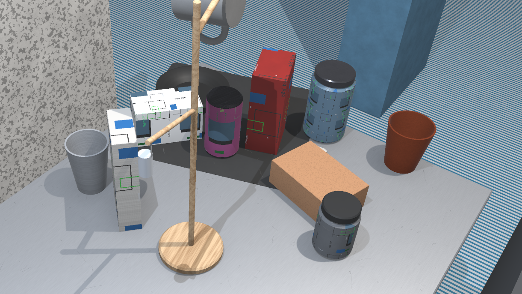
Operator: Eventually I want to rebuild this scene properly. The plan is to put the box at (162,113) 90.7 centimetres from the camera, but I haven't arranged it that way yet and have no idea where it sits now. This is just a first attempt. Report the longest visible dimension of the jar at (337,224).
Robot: 10.9 centimetres.
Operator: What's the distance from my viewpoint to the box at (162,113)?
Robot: Depth: 114.4 centimetres.
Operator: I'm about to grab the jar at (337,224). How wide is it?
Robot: It's about 6.4 centimetres across.
